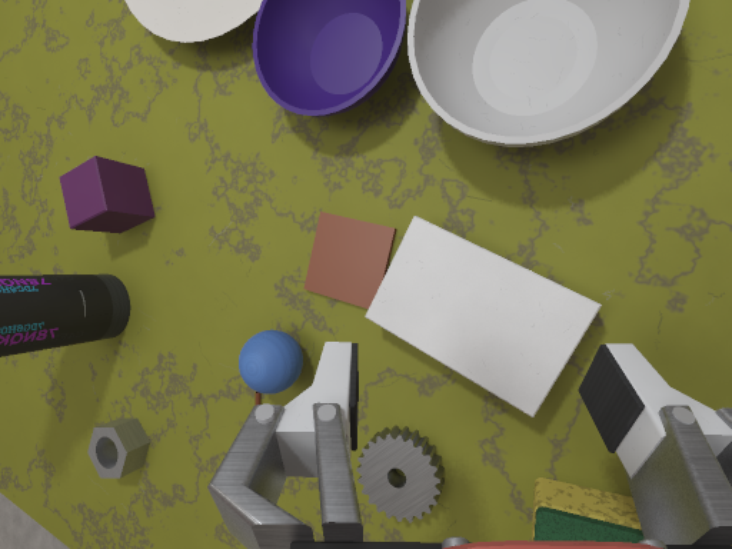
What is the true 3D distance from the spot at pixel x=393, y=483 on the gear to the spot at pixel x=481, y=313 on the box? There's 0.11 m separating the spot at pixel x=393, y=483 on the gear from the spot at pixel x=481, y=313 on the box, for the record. 0.11 m
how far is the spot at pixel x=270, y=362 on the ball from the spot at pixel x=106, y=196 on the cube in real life 0.163 m
